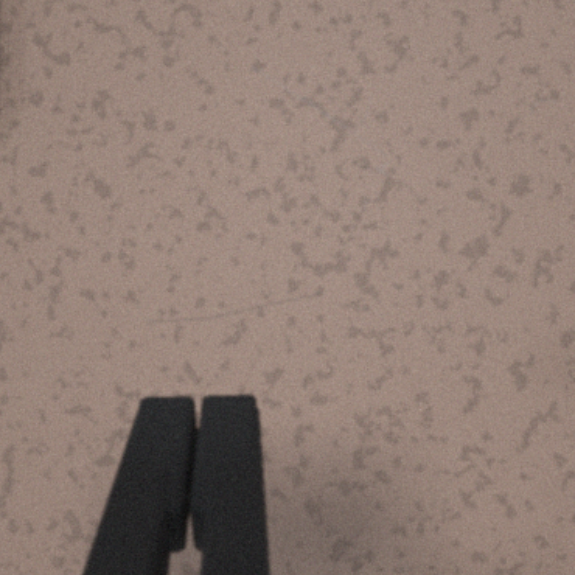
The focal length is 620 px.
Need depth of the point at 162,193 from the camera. 15.6 centimetres
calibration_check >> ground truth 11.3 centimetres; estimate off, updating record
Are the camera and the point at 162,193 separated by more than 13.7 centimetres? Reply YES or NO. NO
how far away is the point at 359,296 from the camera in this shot 11.1 centimetres
